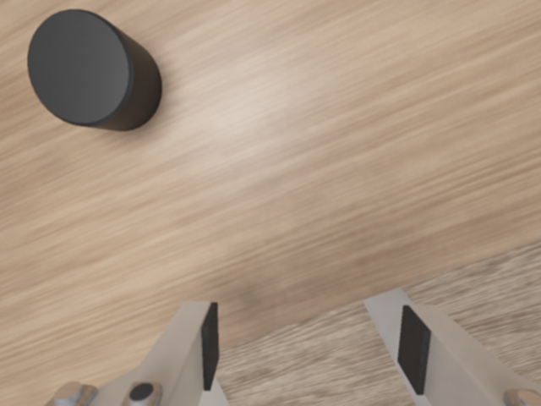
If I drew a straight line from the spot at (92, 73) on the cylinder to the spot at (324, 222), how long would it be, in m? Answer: 0.105 m.
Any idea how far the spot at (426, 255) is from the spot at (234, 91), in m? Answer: 0.111 m.
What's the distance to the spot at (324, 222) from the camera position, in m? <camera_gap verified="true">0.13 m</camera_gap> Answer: 0.13 m.
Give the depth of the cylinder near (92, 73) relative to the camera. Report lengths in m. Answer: 0.099 m.
